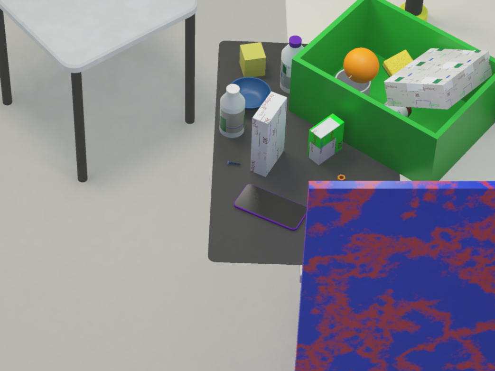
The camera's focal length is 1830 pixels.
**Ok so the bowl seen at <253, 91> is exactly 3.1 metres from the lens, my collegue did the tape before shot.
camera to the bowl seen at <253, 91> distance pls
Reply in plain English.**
I'll go with the given 3.1 metres.

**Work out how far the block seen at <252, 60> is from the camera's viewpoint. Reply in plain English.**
It's 3.1 metres away.

